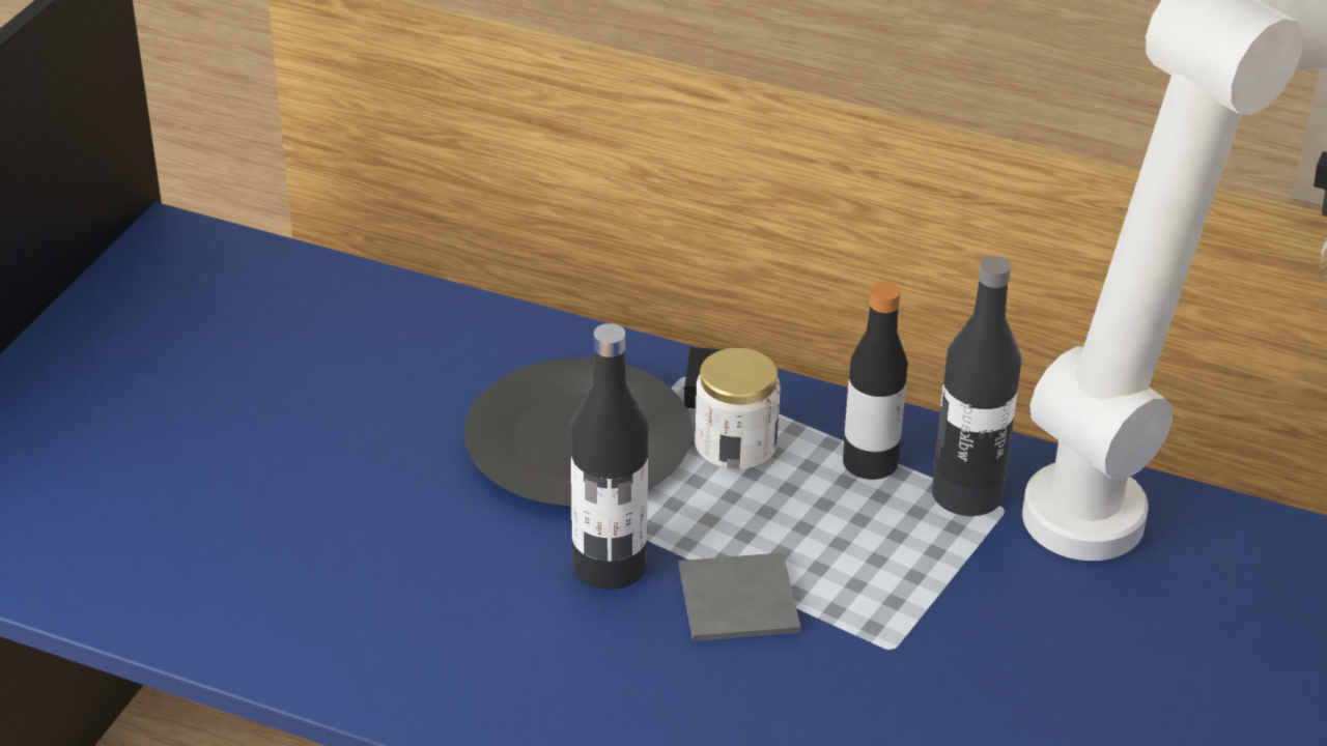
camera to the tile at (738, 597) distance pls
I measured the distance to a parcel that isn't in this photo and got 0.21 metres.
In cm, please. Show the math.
Real size ≈ 10.8 cm
Endpoints: (686, 600), (792, 592)
Size in pixels = √((792 - 686)² + (600 - 592)²) = 106 px
Focal length ≈ 2420 px
Depth = focal length · real size / size in pixels = 2420 · 10.8 / 106 = 246.6 cm
